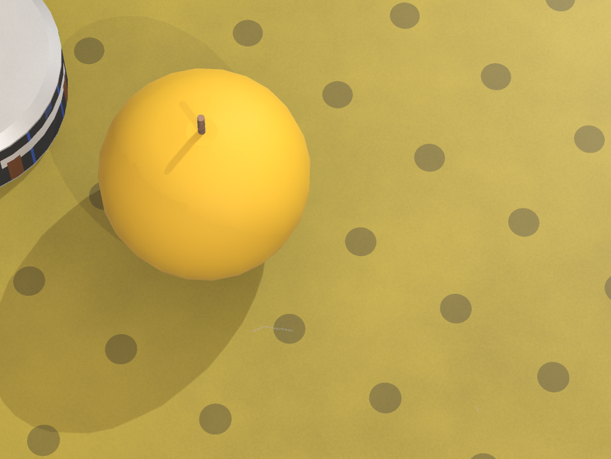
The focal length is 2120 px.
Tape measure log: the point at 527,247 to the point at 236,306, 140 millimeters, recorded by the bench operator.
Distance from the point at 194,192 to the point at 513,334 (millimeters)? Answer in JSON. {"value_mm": 171}
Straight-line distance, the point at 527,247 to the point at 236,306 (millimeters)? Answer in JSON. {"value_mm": 140}
